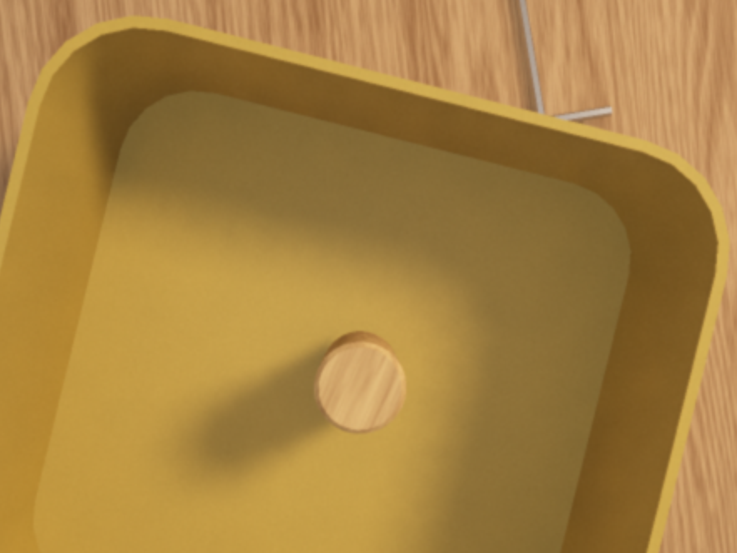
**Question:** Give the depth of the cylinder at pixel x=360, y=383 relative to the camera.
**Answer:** In camera coordinates, the cylinder at pixel x=360, y=383 has a depth of 0.223m.

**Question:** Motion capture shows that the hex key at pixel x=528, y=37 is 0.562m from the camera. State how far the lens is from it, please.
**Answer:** Seen from the camera, the hex key at pixel x=528, y=37 lies at a depth of 0.562m.

